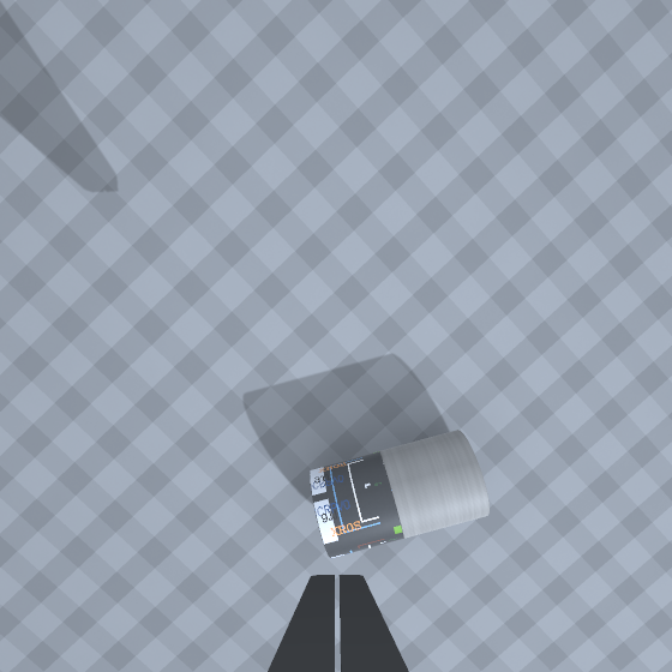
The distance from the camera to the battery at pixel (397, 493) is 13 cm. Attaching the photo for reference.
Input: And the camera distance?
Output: 13 cm from the camera.
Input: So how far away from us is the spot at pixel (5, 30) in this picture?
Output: 13.6 cm from the camera.
